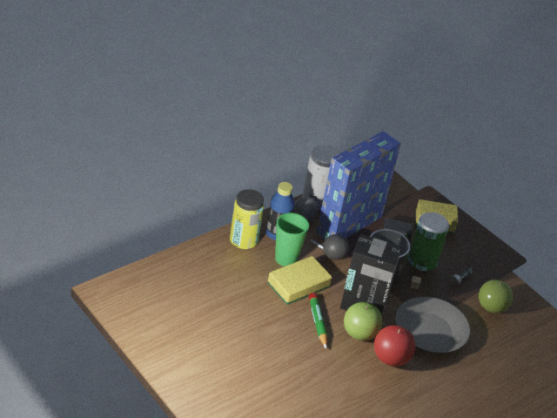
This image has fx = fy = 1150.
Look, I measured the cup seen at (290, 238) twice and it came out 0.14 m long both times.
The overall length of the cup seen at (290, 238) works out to 0.14 m.
